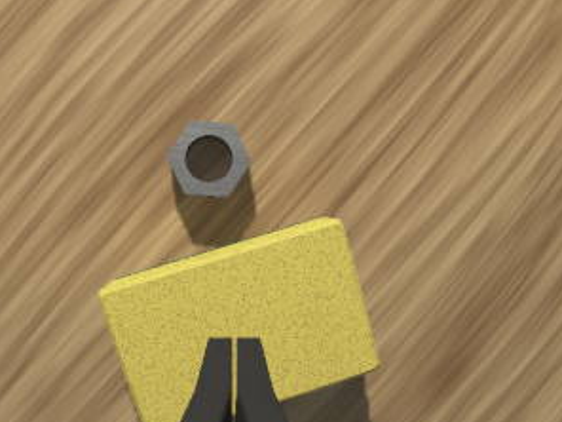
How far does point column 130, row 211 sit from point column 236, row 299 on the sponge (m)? 0.069 m
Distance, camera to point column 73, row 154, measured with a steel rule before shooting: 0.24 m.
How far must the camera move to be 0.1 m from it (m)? 0.14 m
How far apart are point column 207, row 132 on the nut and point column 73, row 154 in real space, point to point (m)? 0.066 m
